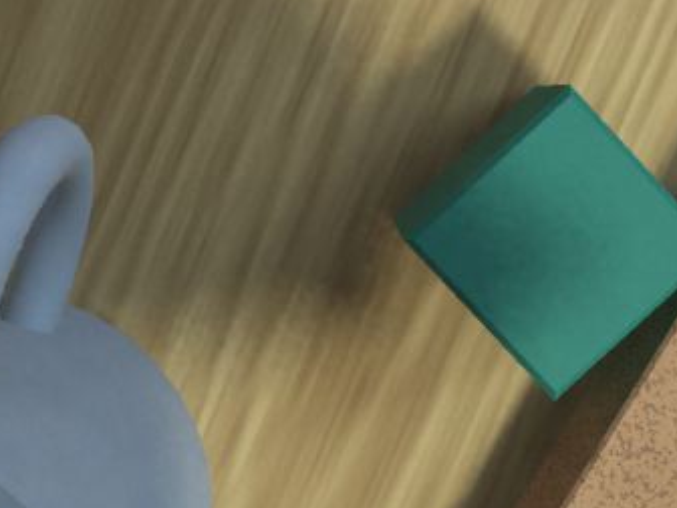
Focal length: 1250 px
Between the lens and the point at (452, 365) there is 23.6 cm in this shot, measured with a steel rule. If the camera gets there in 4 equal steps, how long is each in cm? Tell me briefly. Going by the figure you gave, it's 5.9 centimeters.
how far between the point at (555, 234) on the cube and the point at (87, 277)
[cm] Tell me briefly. I get 8.9 centimeters.
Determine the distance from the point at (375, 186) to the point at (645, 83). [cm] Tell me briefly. 5.4 centimeters
